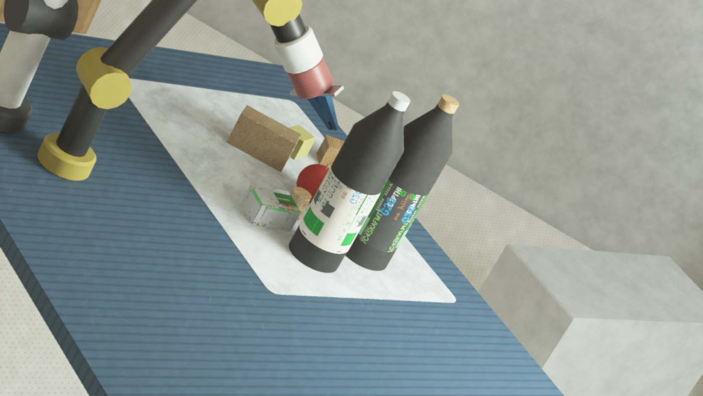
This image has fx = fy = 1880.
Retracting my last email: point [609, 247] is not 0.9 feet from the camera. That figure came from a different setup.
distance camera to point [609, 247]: 19.1 feet.
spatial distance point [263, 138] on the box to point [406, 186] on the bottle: 1 foot.
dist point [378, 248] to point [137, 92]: 1.7 feet.
